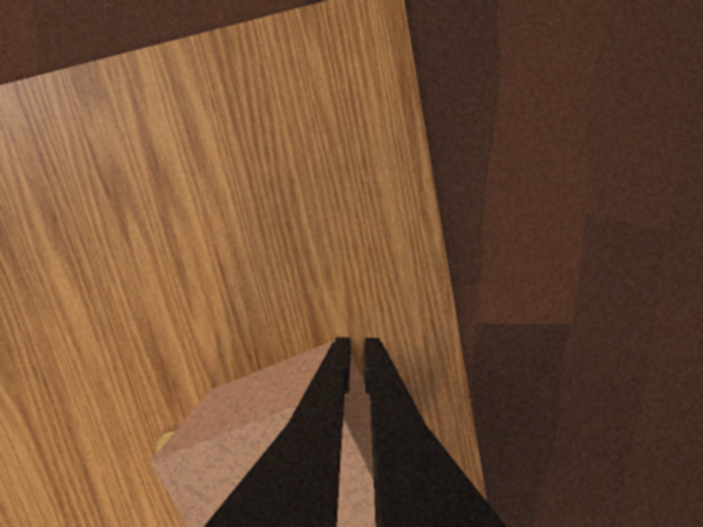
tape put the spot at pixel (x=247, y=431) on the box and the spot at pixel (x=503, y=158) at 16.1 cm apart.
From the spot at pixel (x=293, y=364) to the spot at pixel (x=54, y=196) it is 14.6 cm.
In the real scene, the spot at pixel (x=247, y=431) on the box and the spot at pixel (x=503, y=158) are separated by 16.1 cm, point to point.
